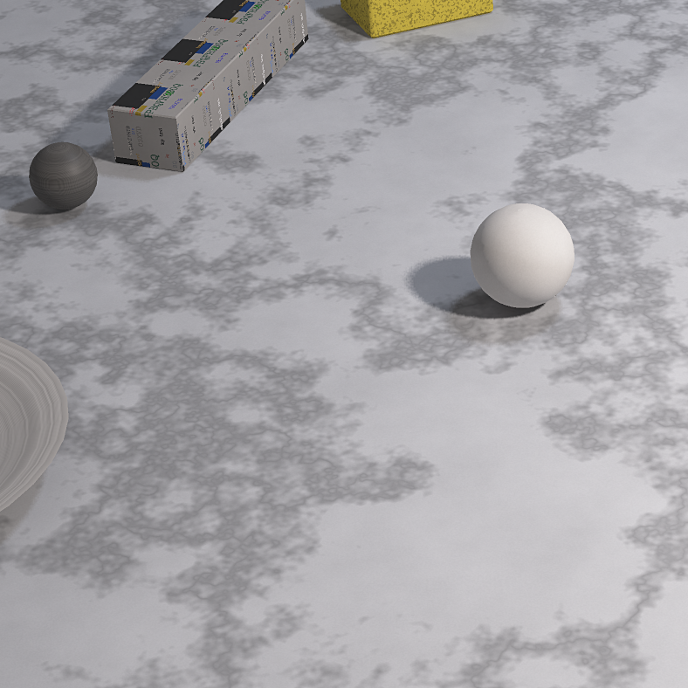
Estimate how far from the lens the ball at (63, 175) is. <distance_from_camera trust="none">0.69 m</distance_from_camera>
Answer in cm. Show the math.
True size ~ 3.9 cm
Edges: (29, 175), (97, 175)
Size in pixels = 97 - 29 = 68 px
Focal length ~ 2080 px
Depth = focal length * true size / size in pixels = 2080 * 3.9 / 68 = 119.3 cm
